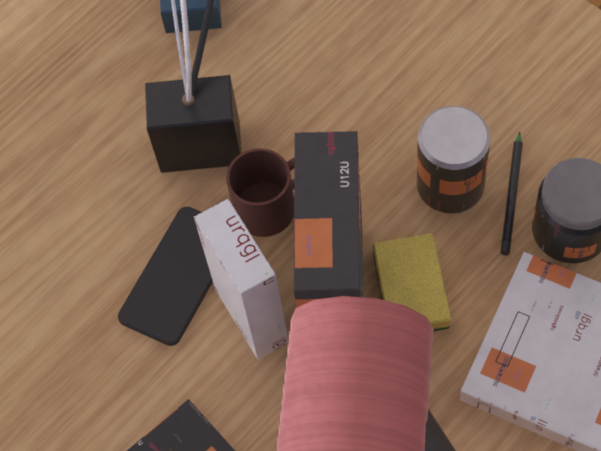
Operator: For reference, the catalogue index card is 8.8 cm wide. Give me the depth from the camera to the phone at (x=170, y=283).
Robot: 147.7 cm.
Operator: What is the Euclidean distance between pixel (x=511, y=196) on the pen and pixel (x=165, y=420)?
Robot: 43.3 cm.
